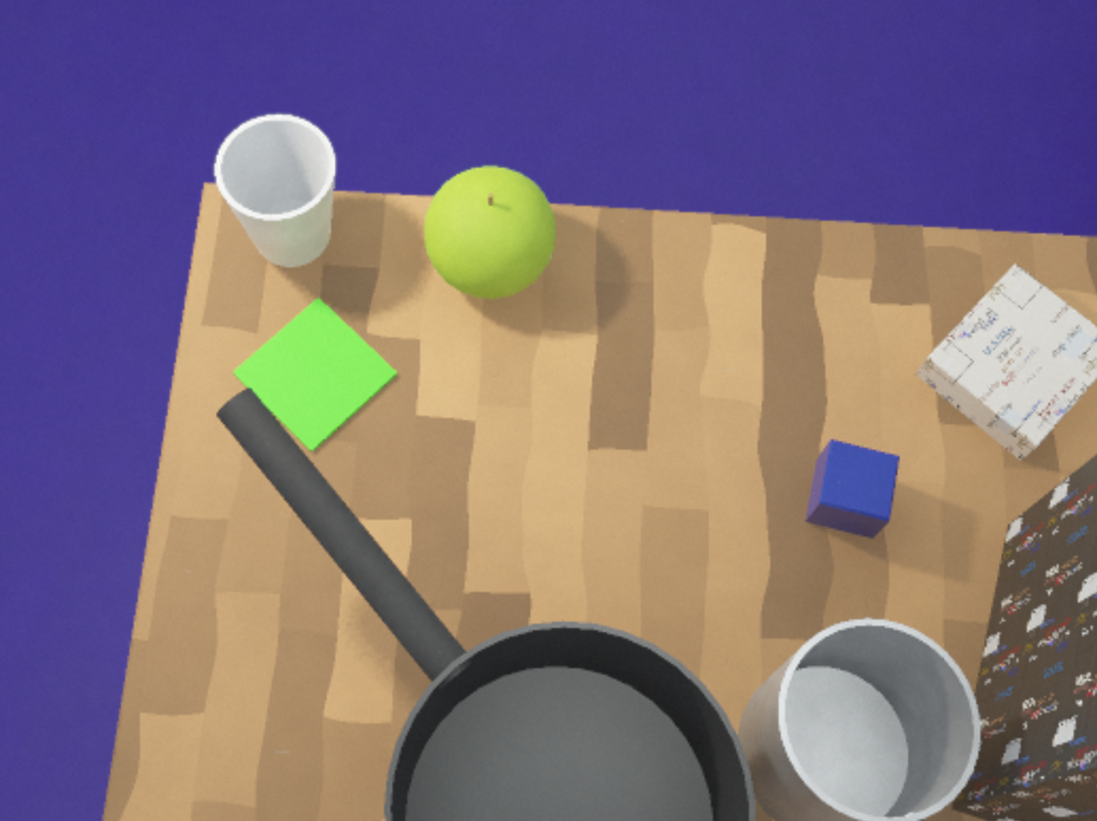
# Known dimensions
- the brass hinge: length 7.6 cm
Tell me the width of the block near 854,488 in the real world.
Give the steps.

Distance ~ 78.5 cm
Edge pixels: (814, 479), (892, 498)
Apparent size = sqrt((892 - 814)**2 + (498 - 479)**2) = 80 px
Focal length ~ 1450 px
Physical size = distance * apparent size / focal length = 78.5 * 80 / 1450 = 4.3 cm
